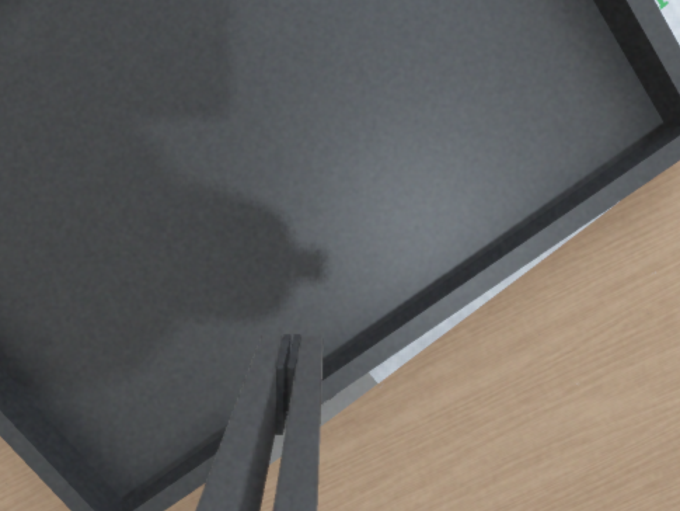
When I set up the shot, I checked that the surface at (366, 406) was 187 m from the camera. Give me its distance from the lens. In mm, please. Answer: I think there's been a mix-up: it looks like 187 millimeters, not 187 m.
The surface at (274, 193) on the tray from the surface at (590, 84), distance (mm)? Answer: 116 millimeters
